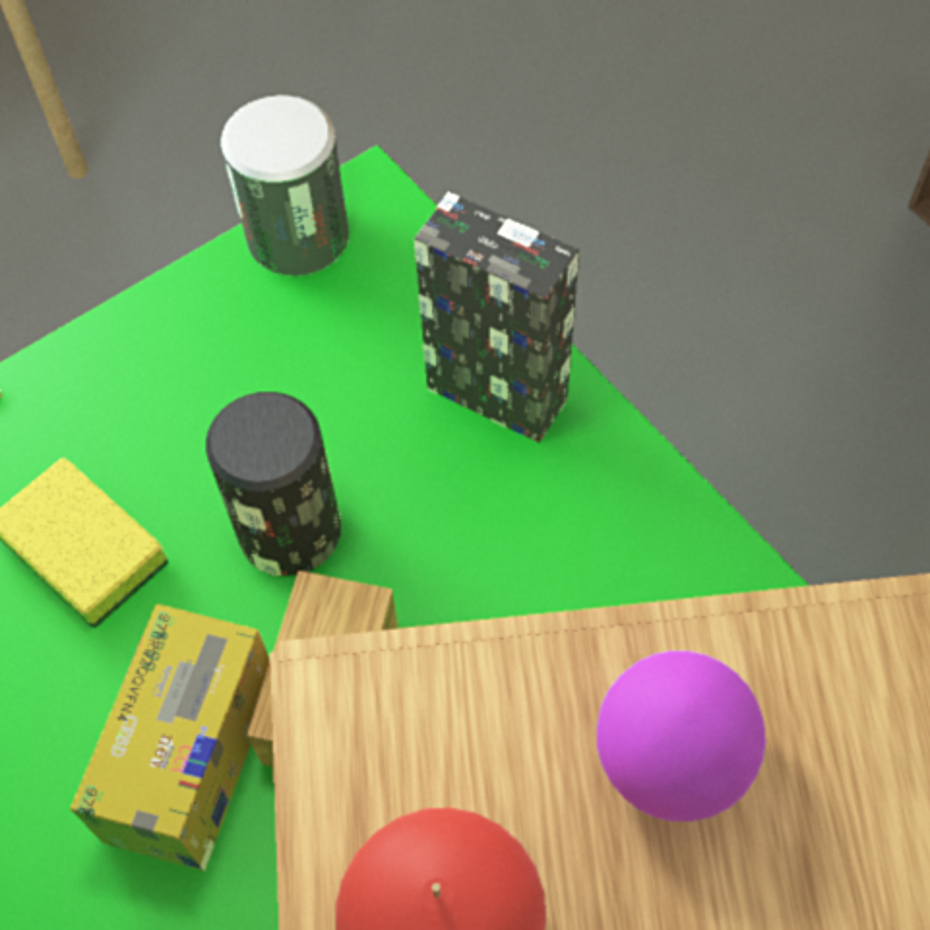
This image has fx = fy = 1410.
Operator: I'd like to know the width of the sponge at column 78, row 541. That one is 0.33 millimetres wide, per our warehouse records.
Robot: I think there's been a mix-up: it looks like 62 millimetres, not 0.33 millimetres.
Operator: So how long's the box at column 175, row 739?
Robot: Approximately 136 millimetres.
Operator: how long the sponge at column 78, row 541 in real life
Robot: Estimated 98 millimetres.
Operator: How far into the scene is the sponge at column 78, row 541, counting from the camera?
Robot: 871 millimetres.
